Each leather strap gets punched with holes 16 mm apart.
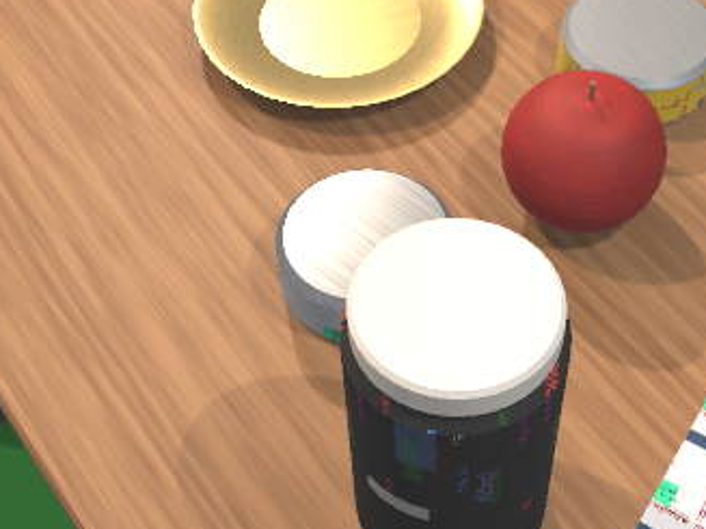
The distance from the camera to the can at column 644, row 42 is 671 mm.
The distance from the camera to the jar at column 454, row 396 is 417 mm.
